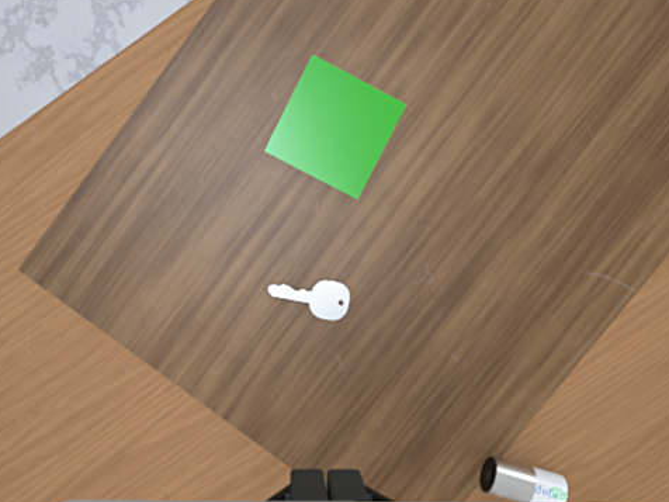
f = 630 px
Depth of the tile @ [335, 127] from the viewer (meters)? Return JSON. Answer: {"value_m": 0.41}
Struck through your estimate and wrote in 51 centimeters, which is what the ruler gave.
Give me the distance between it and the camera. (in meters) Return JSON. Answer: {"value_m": 0.51}
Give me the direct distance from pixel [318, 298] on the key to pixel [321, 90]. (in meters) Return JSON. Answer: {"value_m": 0.167}
